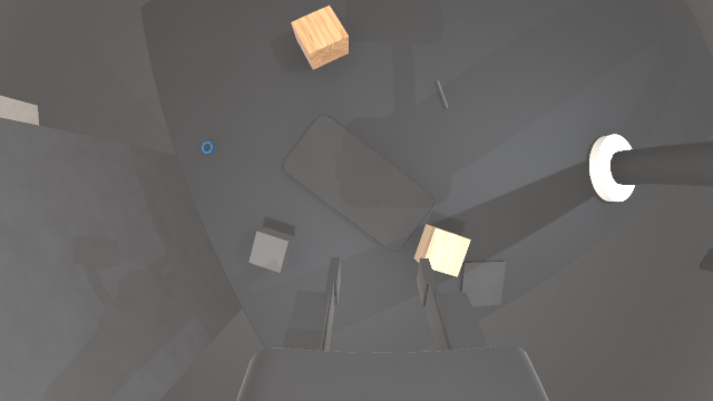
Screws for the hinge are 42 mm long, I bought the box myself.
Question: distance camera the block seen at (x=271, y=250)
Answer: 282 mm.

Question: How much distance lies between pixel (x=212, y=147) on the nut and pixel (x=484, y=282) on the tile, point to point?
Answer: 331 mm.

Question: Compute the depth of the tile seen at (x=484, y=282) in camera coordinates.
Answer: 317 mm.

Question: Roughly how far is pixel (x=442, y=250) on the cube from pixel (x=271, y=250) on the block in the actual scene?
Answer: 161 mm.

